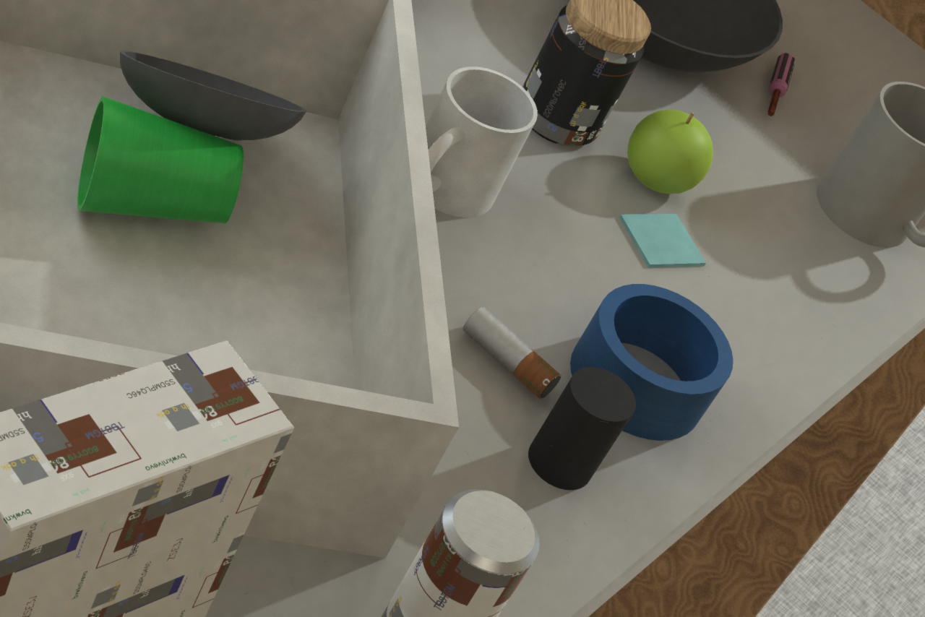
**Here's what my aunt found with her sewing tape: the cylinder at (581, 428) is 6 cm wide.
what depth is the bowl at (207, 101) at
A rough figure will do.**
164 cm.

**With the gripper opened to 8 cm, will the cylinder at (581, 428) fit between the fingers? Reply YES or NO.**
YES.

